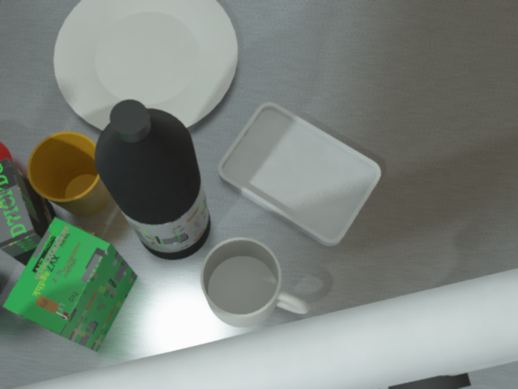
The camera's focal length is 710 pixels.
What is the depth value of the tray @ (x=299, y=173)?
0.864 m

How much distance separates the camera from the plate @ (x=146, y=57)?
0.912 m

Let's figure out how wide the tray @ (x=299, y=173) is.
0.12 m

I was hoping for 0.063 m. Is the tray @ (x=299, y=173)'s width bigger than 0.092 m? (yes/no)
Yes

